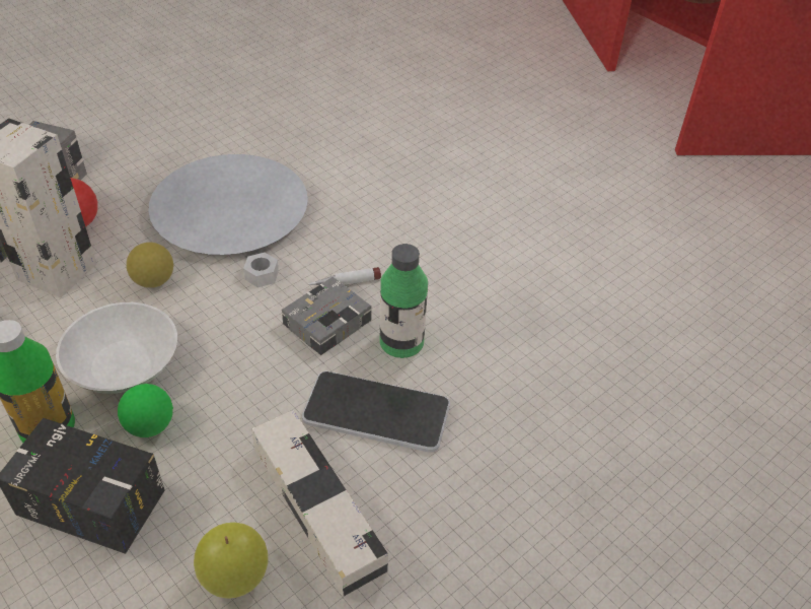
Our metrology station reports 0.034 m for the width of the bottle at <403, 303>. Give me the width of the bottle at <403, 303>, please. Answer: 0.034 m
